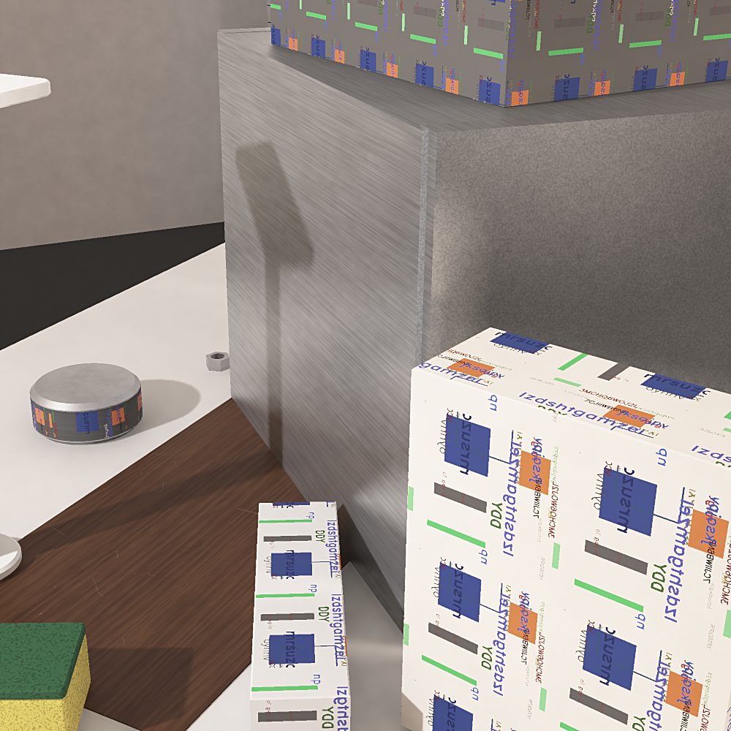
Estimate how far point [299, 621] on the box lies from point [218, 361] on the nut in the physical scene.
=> Roughly 16.9 inches
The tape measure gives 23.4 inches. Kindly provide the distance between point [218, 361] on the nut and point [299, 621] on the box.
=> 23.4 inches
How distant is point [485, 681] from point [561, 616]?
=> Roughly 3.6 inches
